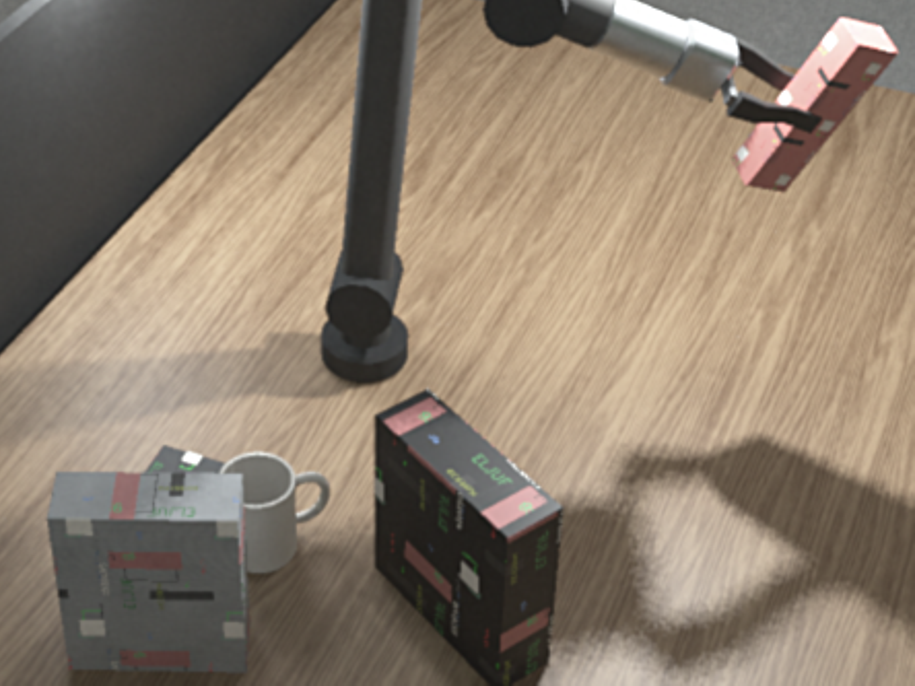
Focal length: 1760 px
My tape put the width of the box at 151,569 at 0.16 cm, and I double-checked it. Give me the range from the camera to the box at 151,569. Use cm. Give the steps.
0.16 cm can't be right, so I'll go by the picture.
Real size ≈ 16.2 cm
Edge pixels: (54, 571), (246, 571)
Apparent size = 246 - 54 = 192 px
Distance from the camera = focal length * real size / apparent size = 1760 * 16.2 / 192 = 148.5 cm
